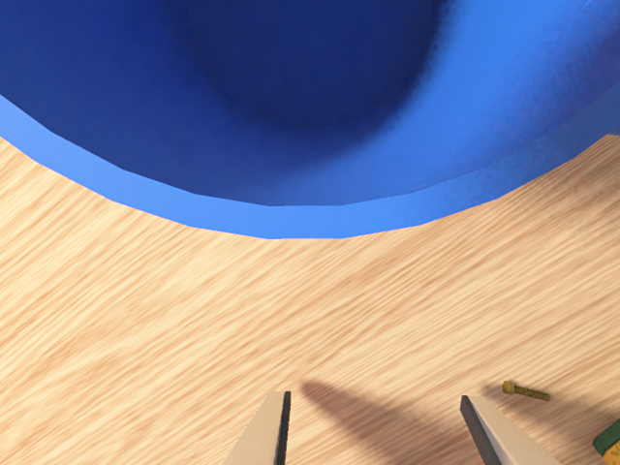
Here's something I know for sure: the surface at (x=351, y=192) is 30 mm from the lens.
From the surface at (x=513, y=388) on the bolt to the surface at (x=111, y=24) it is 132 mm.
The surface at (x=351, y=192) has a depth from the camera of 30 mm.
